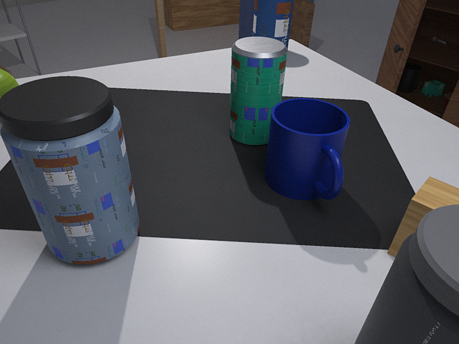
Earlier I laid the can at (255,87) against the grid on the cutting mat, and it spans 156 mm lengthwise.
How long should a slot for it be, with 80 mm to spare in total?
Going by the figure you gave, it's 236 mm.

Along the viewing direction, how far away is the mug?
That's 439 mm.

